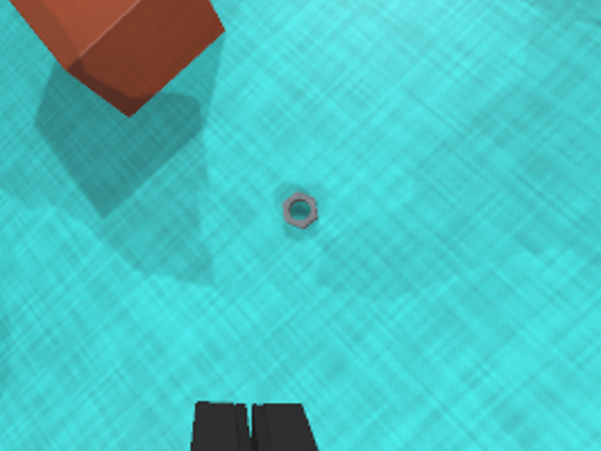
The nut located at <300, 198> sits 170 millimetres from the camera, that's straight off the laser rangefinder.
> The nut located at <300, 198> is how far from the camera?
The camera sees the nut located at <300, 198> at a depth of 170 millimetres.
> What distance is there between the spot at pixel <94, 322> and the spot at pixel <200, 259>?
As the crow flies, the spot at pixel <94, 322> to the spot at pixel <200, 259> is 42 millimetres.
